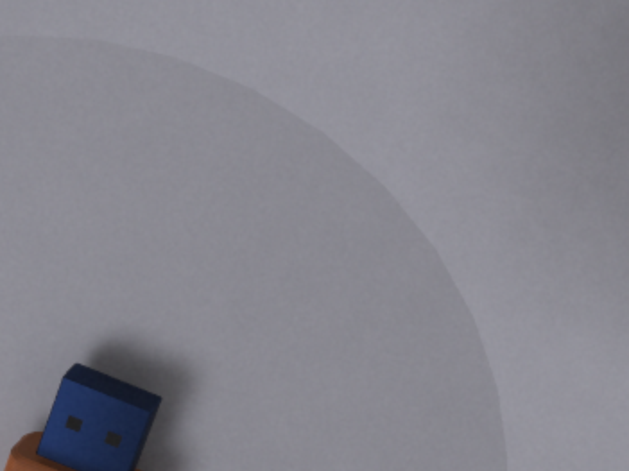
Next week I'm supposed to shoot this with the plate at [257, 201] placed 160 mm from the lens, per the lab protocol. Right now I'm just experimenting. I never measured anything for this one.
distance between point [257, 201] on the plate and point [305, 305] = 15 mm
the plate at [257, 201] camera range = 158 mm
